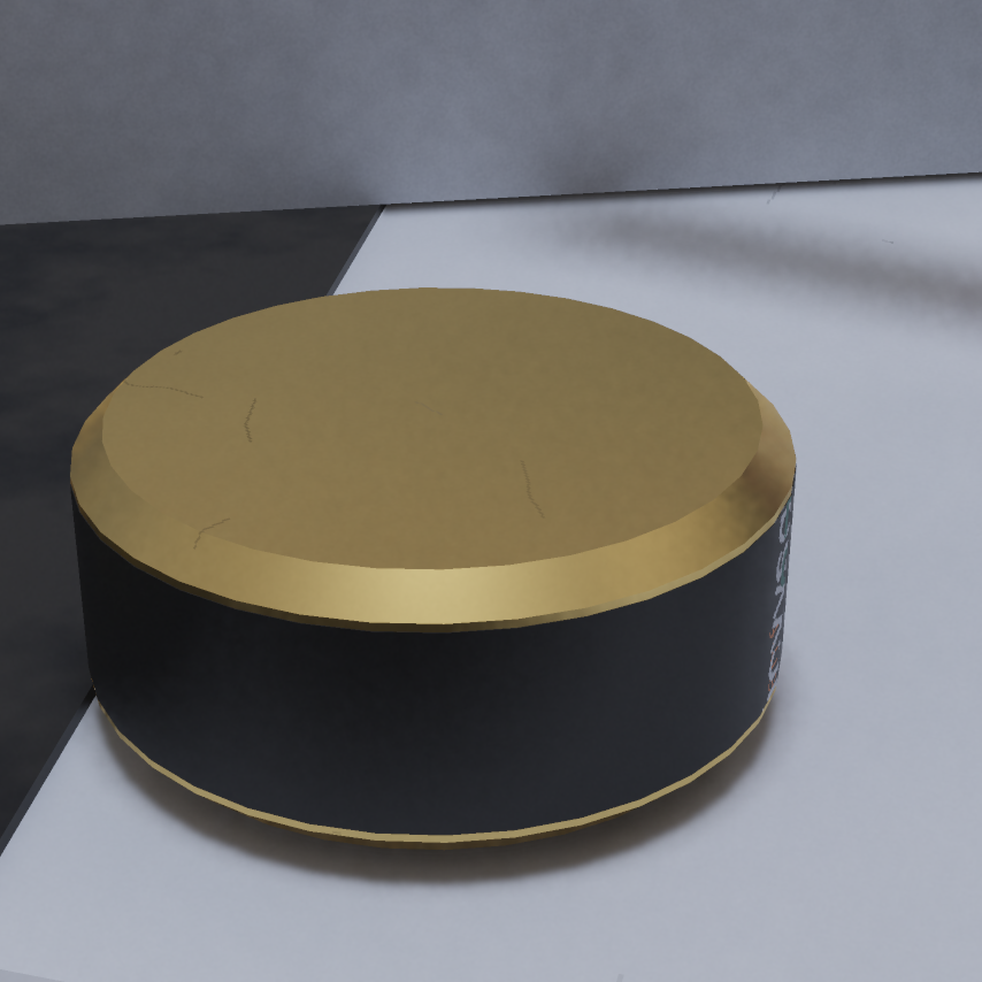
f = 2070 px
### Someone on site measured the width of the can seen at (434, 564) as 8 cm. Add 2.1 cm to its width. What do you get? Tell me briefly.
Going by the figure you gave, it's 10.1 cm.

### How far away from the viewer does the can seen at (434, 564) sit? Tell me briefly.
The depth is 20.9 cm.

